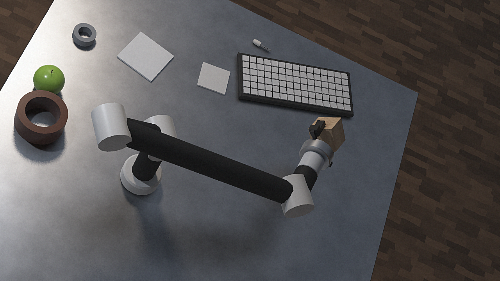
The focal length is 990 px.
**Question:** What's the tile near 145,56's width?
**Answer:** Approx. 0.1m

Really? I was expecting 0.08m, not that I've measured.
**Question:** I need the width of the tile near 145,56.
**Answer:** Approx. 0.1m

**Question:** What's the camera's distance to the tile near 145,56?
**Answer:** Approx. 2.36m

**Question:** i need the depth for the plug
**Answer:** Approx. 2.49m

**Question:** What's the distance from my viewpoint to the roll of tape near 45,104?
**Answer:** Approx. 2.19m

